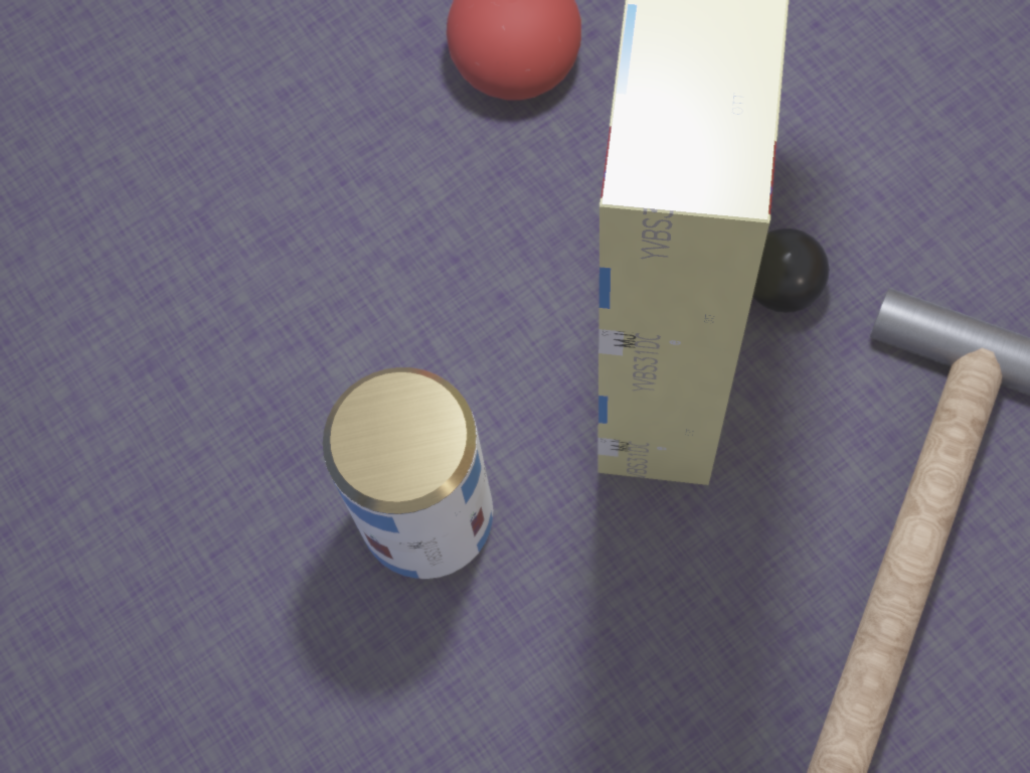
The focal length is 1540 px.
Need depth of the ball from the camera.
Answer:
29.9in.
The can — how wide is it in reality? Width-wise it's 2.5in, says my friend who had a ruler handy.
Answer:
2.5in.
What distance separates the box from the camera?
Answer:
20.4in.
